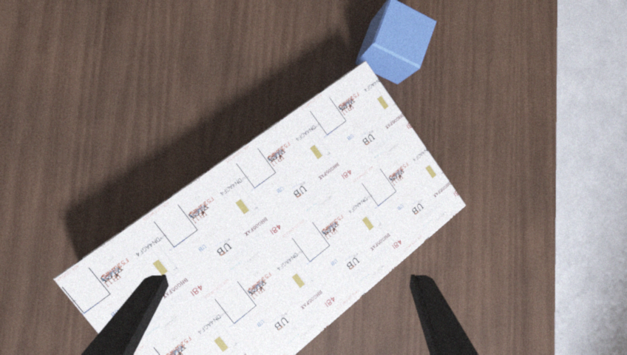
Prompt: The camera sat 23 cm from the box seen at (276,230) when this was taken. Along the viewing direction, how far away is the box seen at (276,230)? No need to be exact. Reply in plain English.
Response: 23 cm from the camera.

